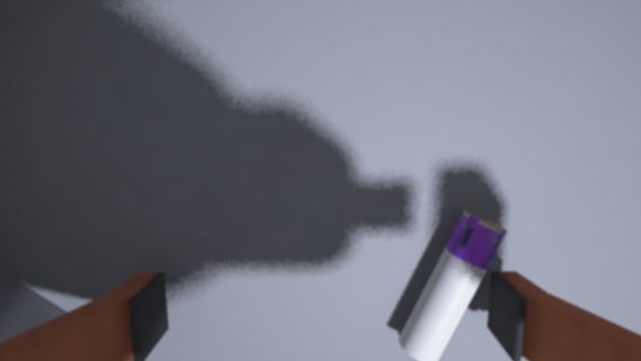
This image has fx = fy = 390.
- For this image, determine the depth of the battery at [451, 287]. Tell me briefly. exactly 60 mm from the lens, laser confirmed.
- From what you told me, 60 mm.
